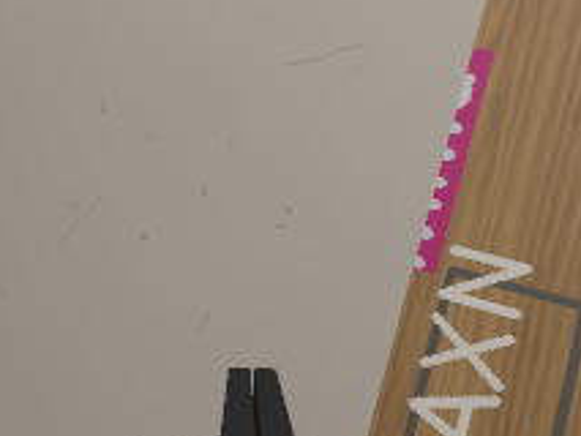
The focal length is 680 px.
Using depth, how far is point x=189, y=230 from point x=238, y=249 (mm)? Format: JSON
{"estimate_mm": 17}
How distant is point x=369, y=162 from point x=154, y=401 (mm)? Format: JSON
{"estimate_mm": 96}
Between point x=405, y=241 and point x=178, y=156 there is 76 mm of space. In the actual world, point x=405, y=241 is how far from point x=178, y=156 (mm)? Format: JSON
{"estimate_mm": 76}
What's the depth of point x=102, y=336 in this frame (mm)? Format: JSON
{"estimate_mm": 209}
